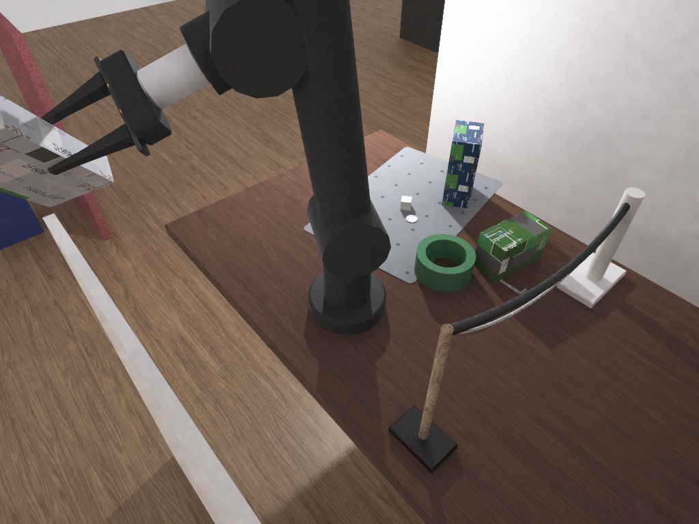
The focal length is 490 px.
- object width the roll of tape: 10.5cm
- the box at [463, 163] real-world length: 18cm
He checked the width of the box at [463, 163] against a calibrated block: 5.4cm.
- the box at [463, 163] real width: 5.4cm
